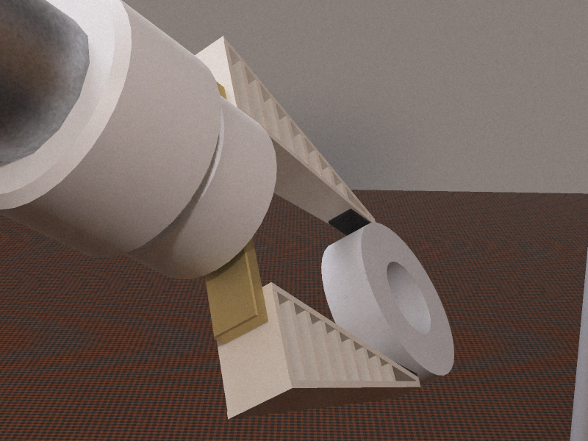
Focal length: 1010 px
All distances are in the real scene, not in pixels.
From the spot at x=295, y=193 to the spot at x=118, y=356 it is 214.7 centimetres.
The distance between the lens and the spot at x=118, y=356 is 247 centimetres.
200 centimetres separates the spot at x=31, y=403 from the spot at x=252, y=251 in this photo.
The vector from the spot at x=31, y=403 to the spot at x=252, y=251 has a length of 200 centimetres.
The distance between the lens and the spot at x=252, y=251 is 31.4 centimetres.
